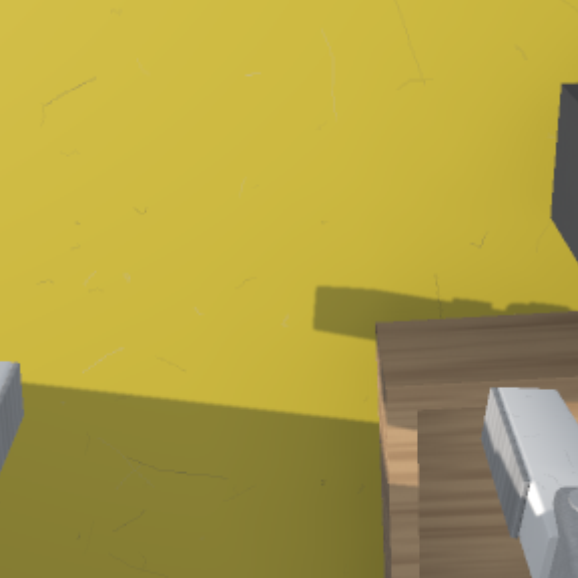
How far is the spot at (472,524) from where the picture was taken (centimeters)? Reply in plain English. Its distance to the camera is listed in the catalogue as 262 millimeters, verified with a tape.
26.2 cm, as you mentioned.
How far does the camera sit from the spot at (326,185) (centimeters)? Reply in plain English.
21.4 cm.
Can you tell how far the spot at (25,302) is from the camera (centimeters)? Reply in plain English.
23 cm from the camera.
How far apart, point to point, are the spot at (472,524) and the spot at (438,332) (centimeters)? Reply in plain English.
It comes to 6.7 cm.
